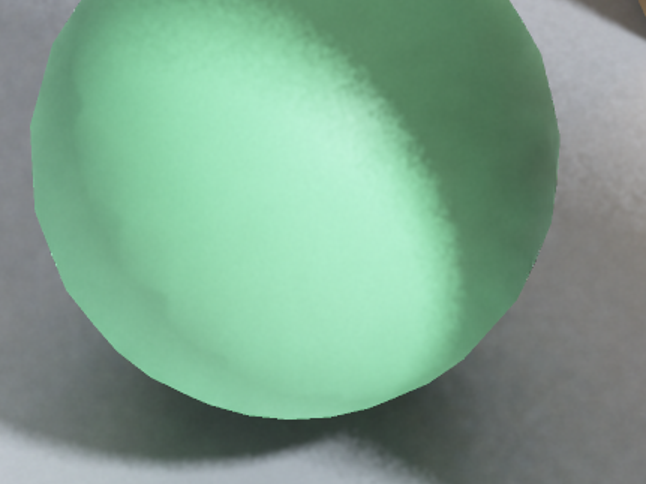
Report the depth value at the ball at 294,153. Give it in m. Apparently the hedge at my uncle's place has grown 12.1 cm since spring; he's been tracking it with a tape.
0.426 metres.
